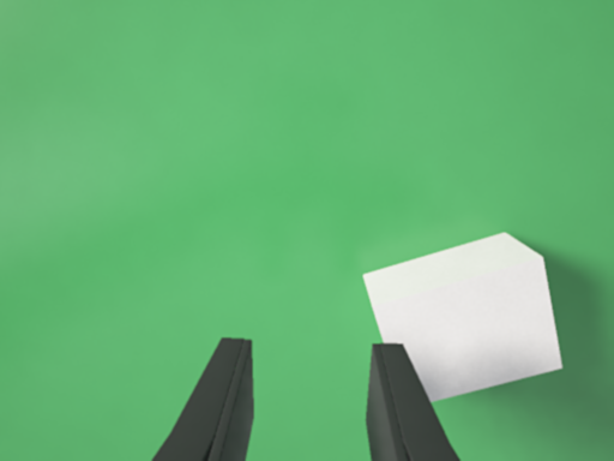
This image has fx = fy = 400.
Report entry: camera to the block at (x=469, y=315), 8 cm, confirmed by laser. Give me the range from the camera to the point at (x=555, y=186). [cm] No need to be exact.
The camera is 9 cm from the point at (x=555, y=186).

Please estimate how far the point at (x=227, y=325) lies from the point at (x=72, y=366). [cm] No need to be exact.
It comes to 4 cm.

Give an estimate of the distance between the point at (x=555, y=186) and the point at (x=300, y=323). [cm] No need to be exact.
I get 7 cm.

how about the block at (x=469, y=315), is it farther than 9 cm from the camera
no

